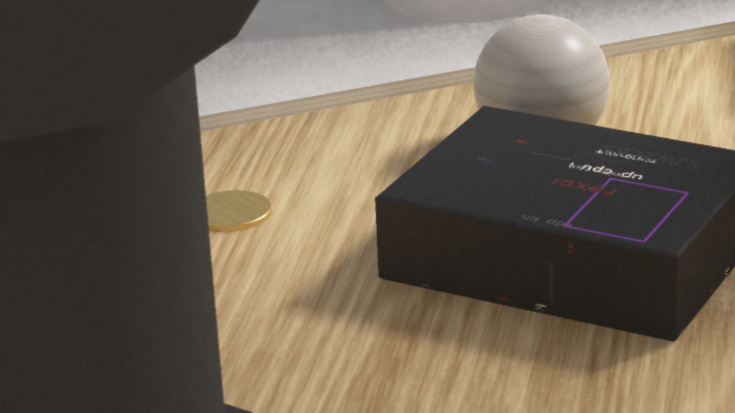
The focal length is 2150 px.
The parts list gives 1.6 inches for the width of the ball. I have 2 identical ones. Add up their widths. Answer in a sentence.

That would be 3.2 inches.

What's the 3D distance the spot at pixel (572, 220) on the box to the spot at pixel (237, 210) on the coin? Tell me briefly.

4.6 inches

